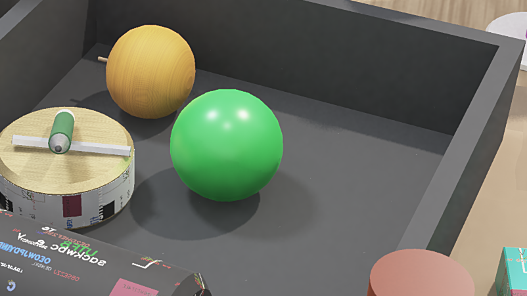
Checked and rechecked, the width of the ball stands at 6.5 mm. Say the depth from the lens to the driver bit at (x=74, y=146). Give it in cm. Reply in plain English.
About 72.8 cm.
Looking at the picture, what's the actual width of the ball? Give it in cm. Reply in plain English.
About 6.5 cm, going by the photo. Is 6.5 mm a typo?
